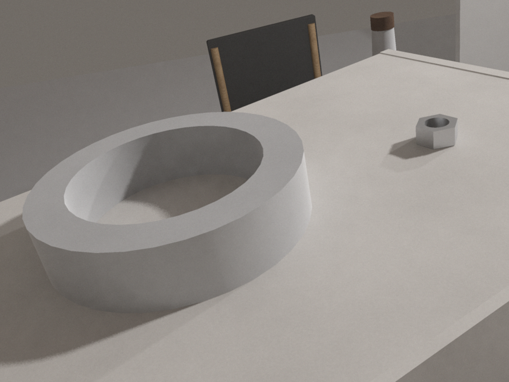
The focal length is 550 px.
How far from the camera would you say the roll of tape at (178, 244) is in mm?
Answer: 164
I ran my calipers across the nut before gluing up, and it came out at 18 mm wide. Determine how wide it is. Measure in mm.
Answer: 18
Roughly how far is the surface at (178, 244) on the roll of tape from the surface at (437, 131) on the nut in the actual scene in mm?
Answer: 135
